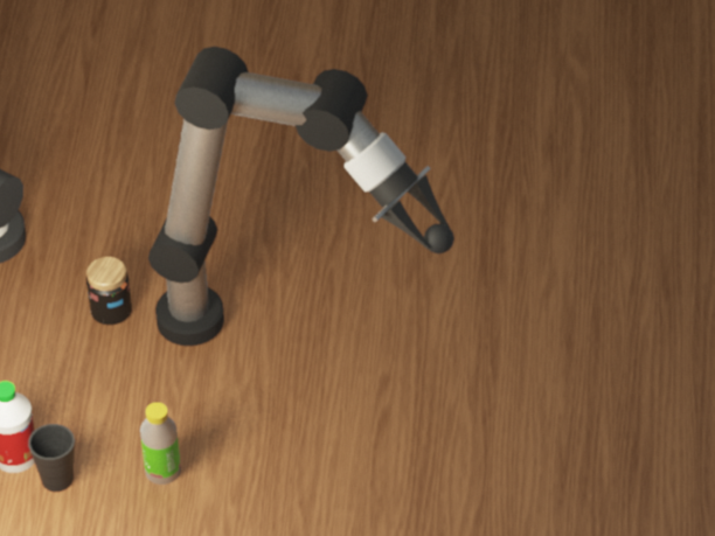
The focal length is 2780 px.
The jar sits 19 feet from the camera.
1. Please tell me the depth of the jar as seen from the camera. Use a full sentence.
The jar has a depth from the camera of 19 feet.
